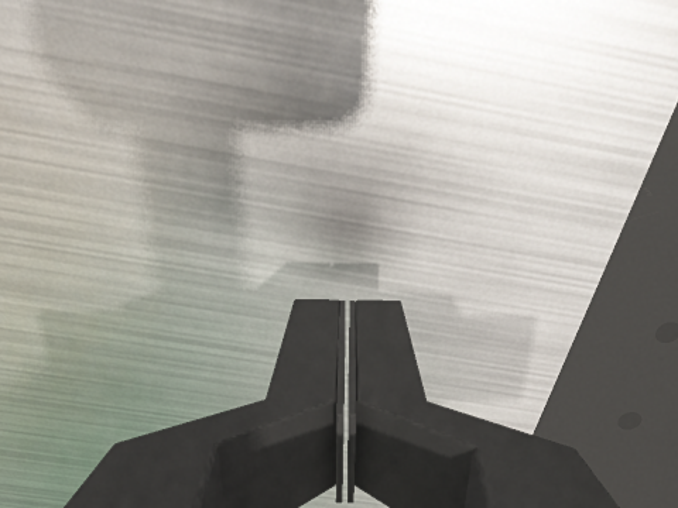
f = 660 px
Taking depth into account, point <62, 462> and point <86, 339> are 3.8 cm apart.
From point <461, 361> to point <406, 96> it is 6 cm.
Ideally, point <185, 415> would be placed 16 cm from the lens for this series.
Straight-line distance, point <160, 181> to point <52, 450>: 7.7 cm.
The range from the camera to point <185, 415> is 15.3 cm.
